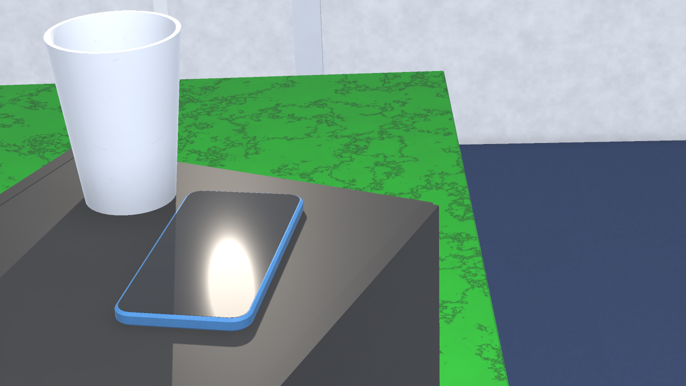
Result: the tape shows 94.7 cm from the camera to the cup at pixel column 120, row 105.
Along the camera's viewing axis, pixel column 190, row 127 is 216.1 cm out.
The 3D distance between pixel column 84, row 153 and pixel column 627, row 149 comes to 397.2 cm.
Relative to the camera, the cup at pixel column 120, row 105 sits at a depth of 94.7 cm.
